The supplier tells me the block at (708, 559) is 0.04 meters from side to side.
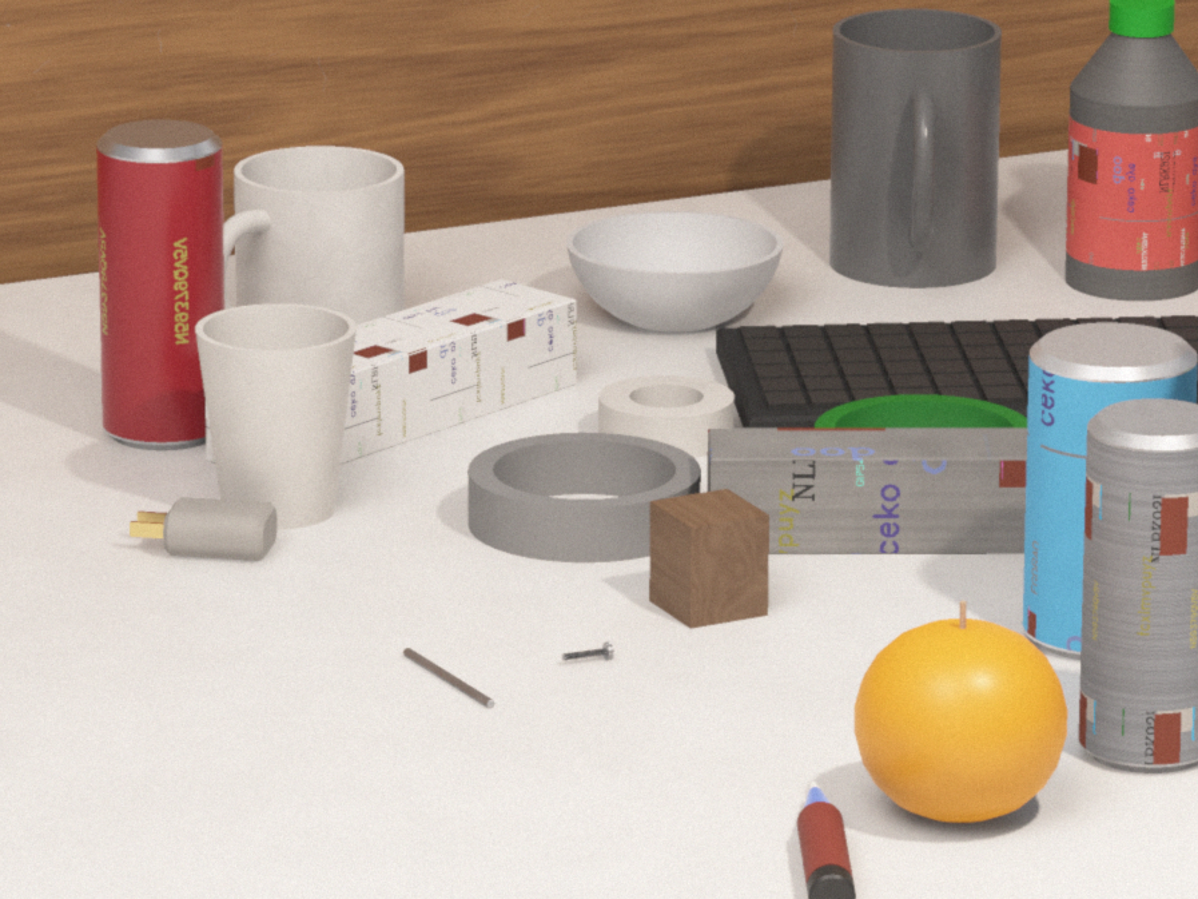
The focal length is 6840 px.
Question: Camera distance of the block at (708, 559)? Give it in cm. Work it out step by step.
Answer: Actual span ≈ 4.0 cm (from the question)
Edge pixels: (649, 559), (768, 559)
Span in the image = 768 - 649 = 119 px
Depth = focal length × actual span / span in the image = 6840 × 4.0 / 119 = 229.9 cm
